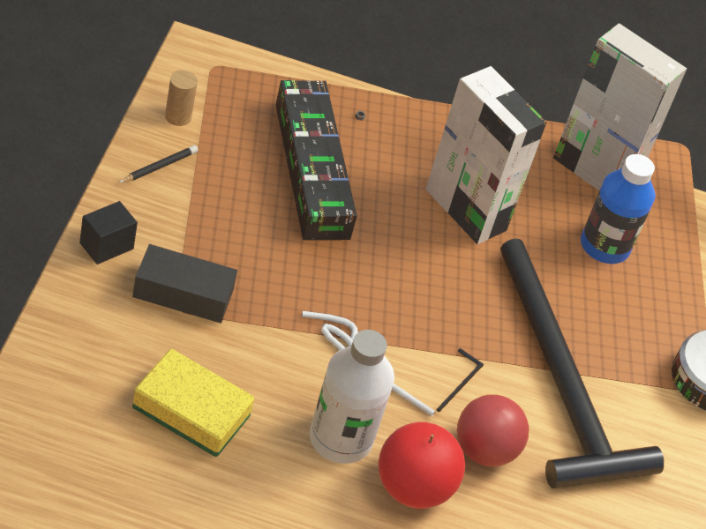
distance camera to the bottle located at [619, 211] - 1.87 meters
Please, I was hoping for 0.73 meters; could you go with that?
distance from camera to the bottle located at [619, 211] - 1.87 meters
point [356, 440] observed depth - 1.67 meters
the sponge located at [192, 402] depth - 1.67 meters
